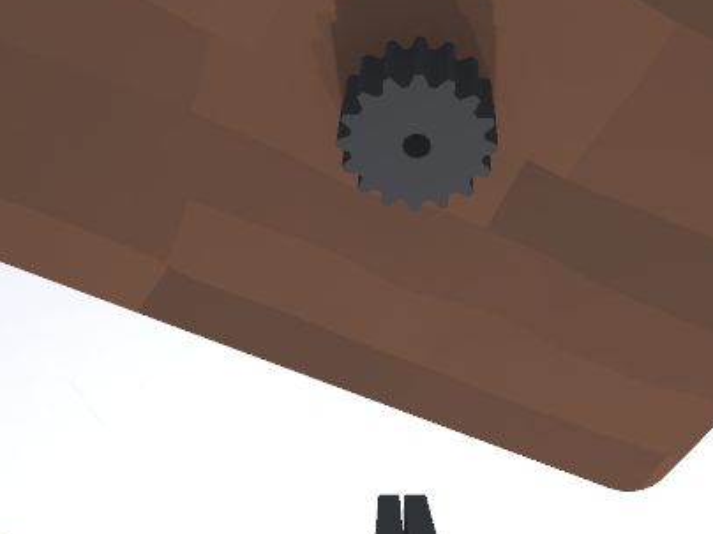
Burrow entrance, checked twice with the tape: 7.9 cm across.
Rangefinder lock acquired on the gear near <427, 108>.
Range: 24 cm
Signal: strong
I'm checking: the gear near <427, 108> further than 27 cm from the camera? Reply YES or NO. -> NO
